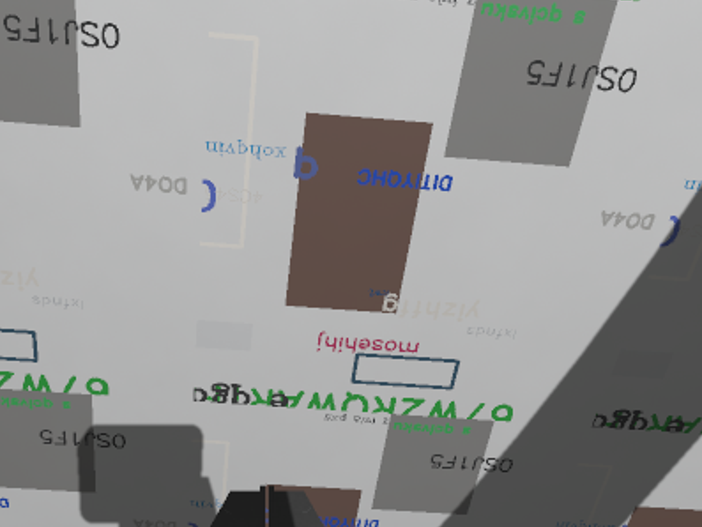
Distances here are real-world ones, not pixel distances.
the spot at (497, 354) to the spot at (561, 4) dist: 16.7 cm
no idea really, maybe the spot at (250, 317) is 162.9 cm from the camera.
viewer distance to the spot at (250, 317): 35.5 cm
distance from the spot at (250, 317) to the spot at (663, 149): 19.9 cm
